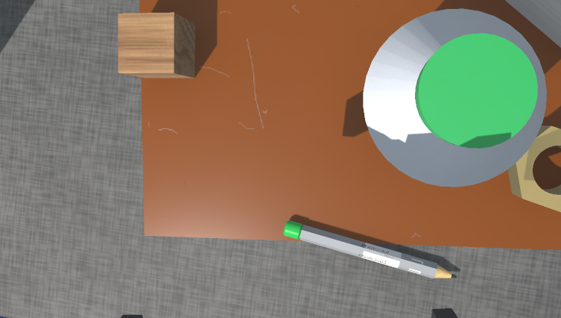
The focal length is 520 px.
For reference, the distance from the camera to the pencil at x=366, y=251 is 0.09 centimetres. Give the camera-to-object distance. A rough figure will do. I think there's been a mix-up: it looks like 28 centimetres, not 0.09 centimetres.
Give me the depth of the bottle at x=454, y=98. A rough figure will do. 14 centimetres.
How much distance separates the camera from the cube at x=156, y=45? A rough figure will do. 27 centimetres.
